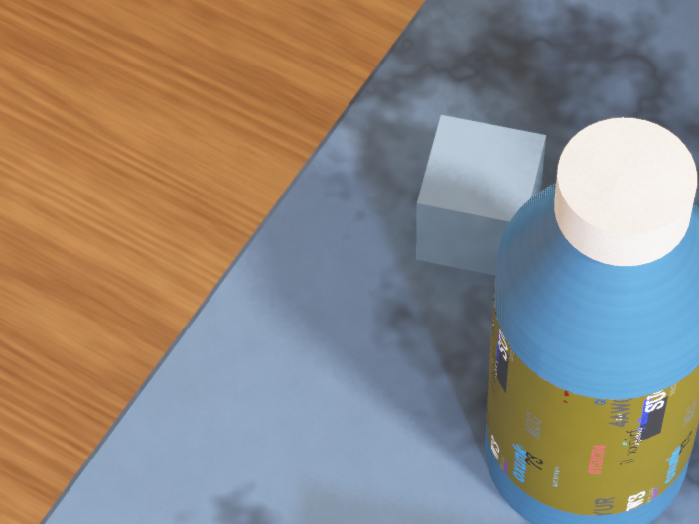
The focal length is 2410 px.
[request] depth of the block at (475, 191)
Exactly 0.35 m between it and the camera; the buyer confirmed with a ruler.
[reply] 0.35 m
